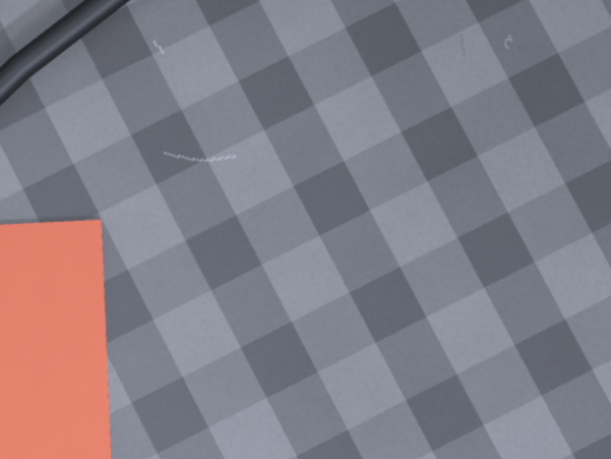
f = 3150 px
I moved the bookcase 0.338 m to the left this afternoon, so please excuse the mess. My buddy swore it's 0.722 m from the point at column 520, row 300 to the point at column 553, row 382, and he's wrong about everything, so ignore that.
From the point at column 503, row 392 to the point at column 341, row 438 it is 0.028 m.
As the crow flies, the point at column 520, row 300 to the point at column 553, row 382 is 0.015 m.
